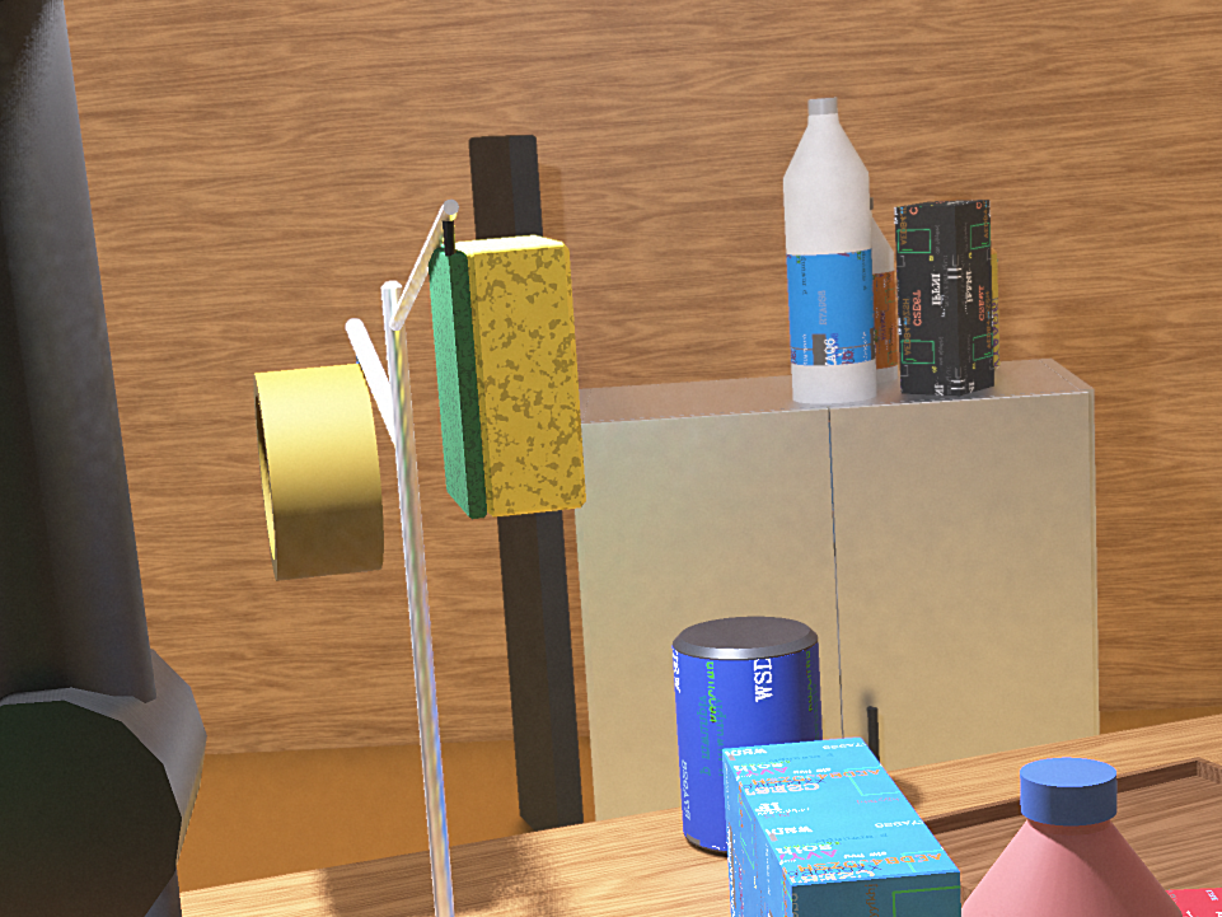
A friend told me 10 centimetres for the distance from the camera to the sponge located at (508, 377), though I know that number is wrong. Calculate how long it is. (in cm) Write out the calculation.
Distance ≈ 68.5 cm
Edges: (497, 240), (519, 512)
Apparent size = √((519 − 497)² + (512 − 240)²) = 273 px
Focal length ≈ 2150 px
Physical size = distance × apparent size / focal length = 68.5 × 273 / 2150 = 8.7 cm
